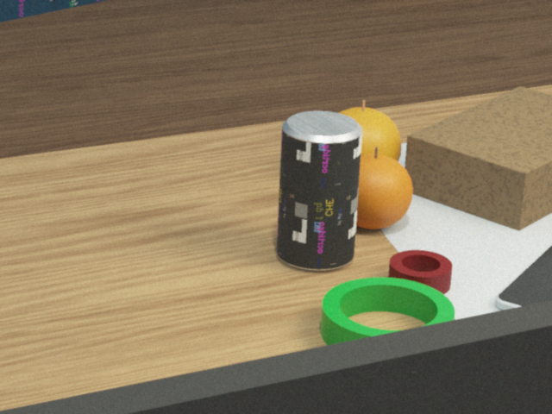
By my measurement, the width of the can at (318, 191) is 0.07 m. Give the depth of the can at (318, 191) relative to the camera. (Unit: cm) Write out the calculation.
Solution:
Physical size = 7.0 cm (as stated)
Edge pixels: (280, 190), (357, 193)
Size in the image = √((357 - 280)² + (193 - 190)²) = 77 px
Focal length ≈ 1620 px
Depth = focal length × physical size / size in the image = 1620 × 7.0 / 77 = 147.3 cm
